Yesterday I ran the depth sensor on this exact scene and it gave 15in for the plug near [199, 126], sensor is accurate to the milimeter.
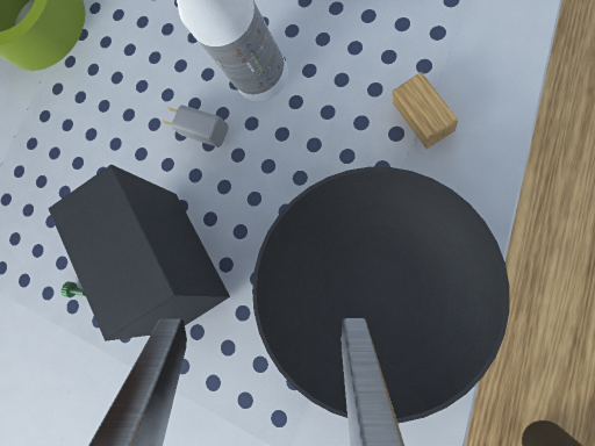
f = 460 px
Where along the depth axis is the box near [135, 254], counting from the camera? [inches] 11.7in
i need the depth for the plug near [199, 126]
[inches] 15in
